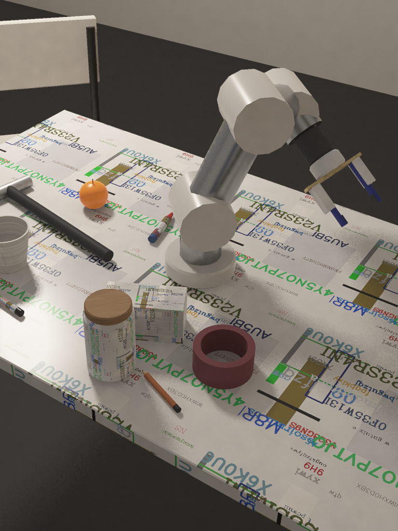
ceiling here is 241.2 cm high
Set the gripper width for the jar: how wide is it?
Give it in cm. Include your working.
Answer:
Distance ≈ 115.4 cm
Opposite edges: (84, 336), (134, 333)
Apparent span = sqrt((134 - 84)^2 + (336 - 333)^2) = 50 px
Focal length ≈ 750 px
Physical span = distance * apparent span / focal length = 115.4 * 50 / 750 = 7.7 cm
